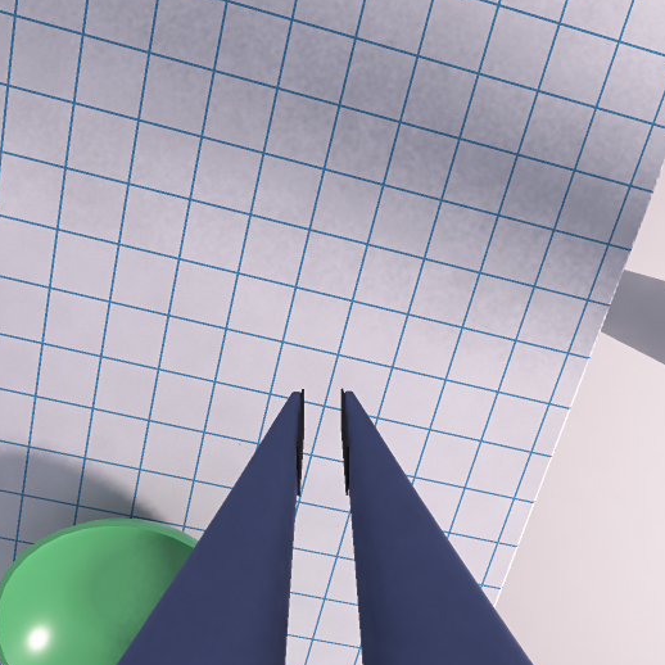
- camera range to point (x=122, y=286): 24.5 centimeters
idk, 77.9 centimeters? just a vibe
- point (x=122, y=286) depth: 24.5 centimeters
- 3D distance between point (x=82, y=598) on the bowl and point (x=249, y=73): 26.7 centimeters
